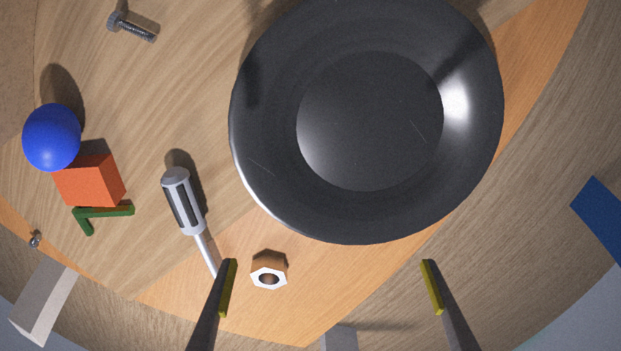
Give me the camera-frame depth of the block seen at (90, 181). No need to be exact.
0.14 m

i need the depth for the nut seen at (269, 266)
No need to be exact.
0.19 m

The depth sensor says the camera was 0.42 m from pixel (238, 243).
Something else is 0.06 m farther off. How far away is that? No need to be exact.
0.48 m

